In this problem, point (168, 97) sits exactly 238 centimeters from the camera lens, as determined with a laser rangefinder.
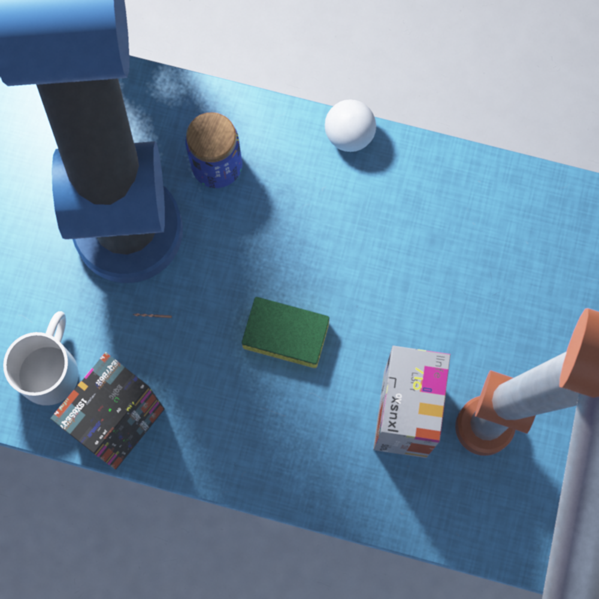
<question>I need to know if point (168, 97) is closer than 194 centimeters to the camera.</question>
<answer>No</answer>
